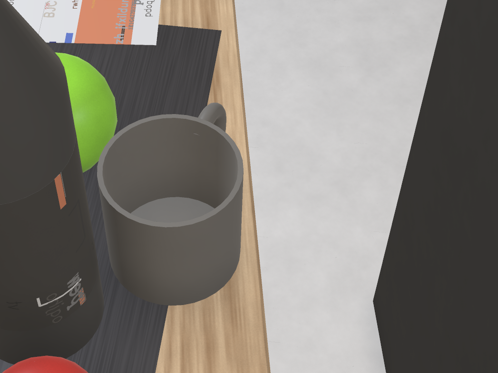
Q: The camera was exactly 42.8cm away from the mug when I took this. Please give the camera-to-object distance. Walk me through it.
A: Distance from the camera = 42.8 cm (your figure)
No estimate is needed, so the answer is 42.8 cm.
